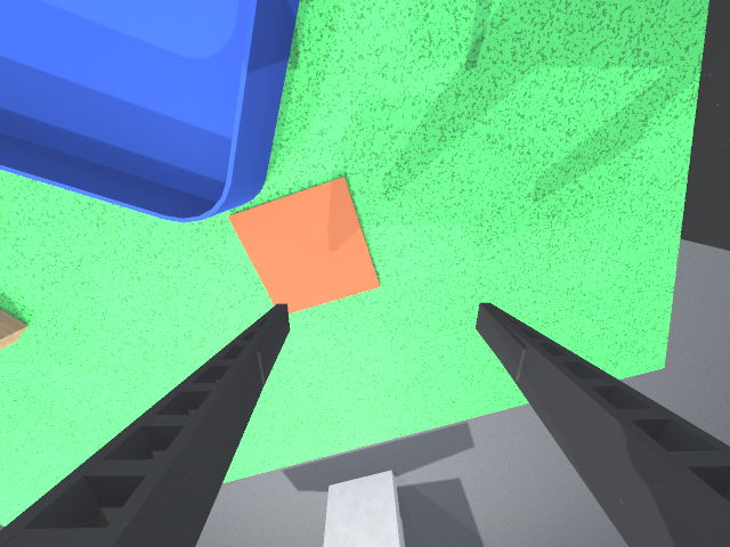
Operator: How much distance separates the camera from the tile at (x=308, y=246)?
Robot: 17.8 centimetres.
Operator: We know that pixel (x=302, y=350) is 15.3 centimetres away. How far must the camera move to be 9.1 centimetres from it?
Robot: 6.2 centimetres.
